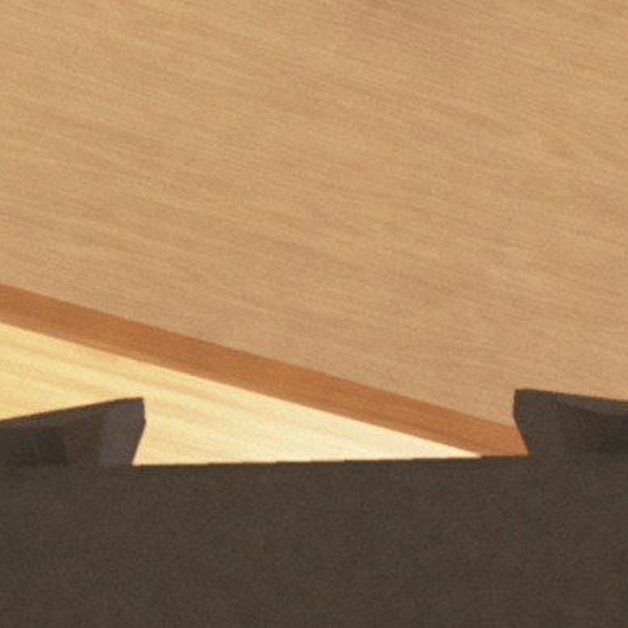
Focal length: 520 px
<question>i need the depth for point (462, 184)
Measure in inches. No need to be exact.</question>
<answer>37 inches</answer>
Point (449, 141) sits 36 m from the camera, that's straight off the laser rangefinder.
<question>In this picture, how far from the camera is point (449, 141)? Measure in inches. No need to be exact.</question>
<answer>It looks closer to 36 inches, so I'd double-check that 36 m.</answer>
